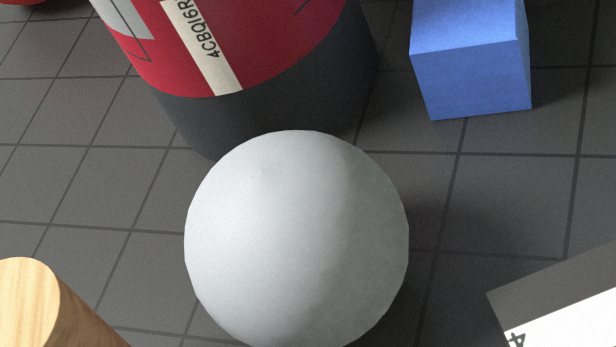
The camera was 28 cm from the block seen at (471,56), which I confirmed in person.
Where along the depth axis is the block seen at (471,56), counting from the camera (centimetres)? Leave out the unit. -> 28
